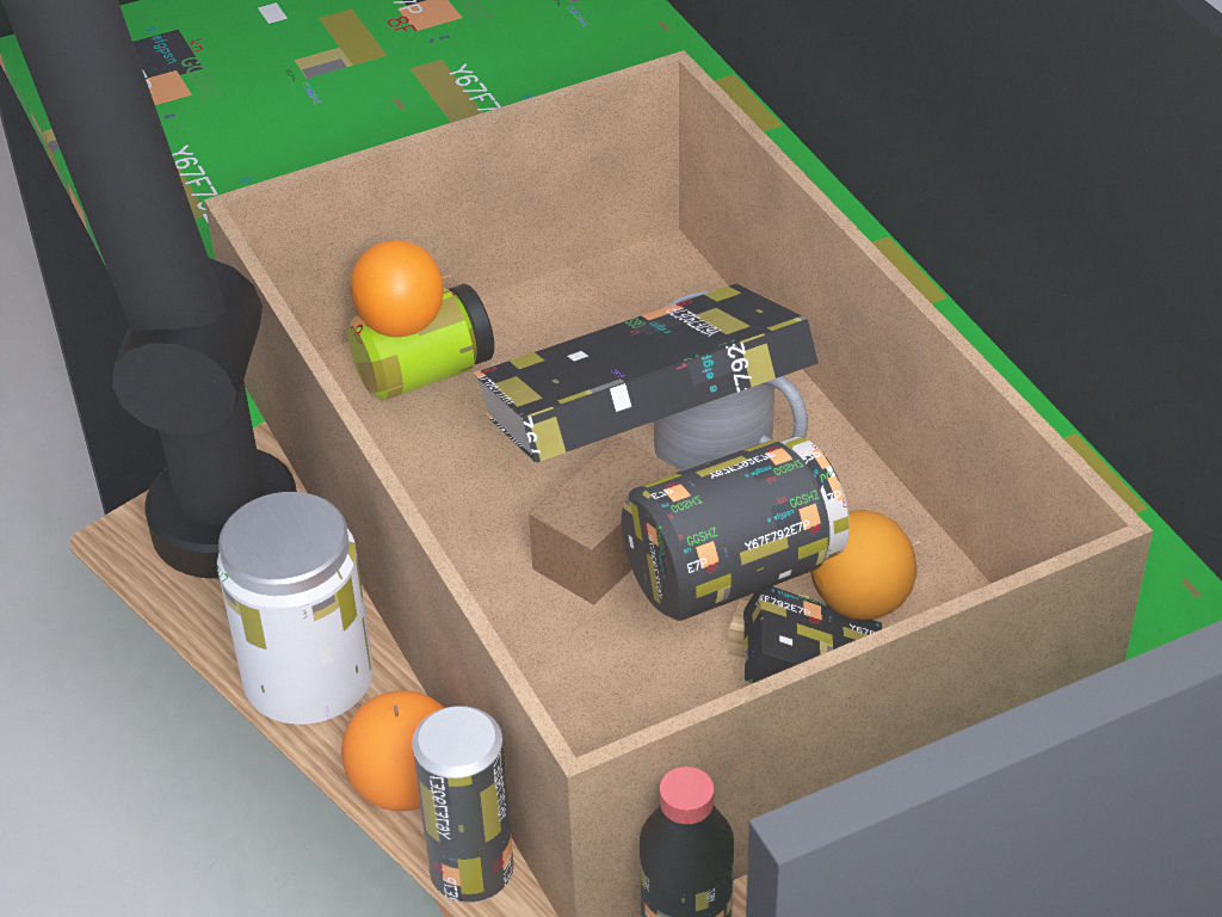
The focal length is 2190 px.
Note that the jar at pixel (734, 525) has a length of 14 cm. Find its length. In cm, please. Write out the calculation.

Actual size = 14.0 cm (as stated)
No estimate is needed, so the answer is 14.0 cm.
